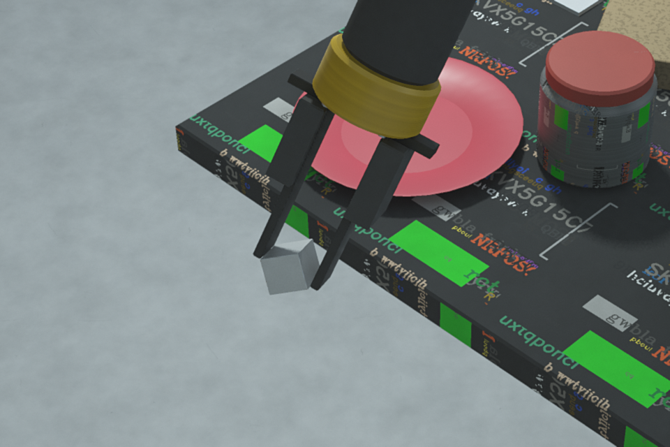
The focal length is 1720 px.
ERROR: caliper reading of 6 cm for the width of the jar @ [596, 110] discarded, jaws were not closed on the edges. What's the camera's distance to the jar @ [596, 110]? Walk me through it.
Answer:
Real span ~ 8.7 cm
Opposite edges: (539, 104), (653, 114)
Span in the image = sqrt((653 - 539)**2 + (114 - 104)**2) = 114 px
Distance = focal length * real span / span in the image = 1720 * 8.7 / 114 = 131.3 cm
